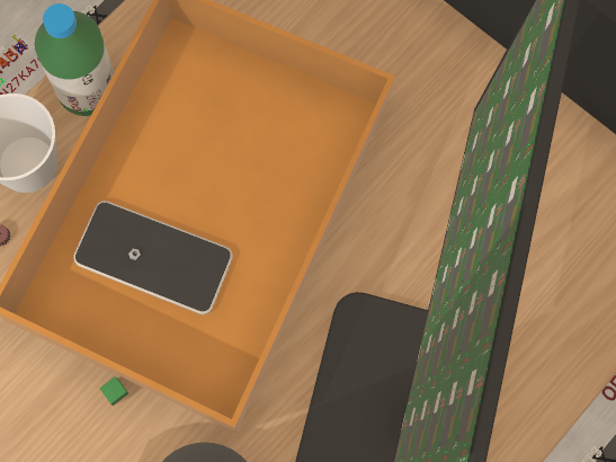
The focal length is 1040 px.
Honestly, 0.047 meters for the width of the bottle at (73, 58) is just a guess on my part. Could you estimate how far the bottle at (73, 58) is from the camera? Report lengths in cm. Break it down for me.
Physical size ≈ 6.4 cm
Opposite edges: (45, 73), (104, 43)
Apparent size = sqrt((104 - 45)^2 + (73 - 43)^2) = 66 px
Depth = focal length * physical size / apparent size = 1040 * 6.4 / 66 = 100.8 cm
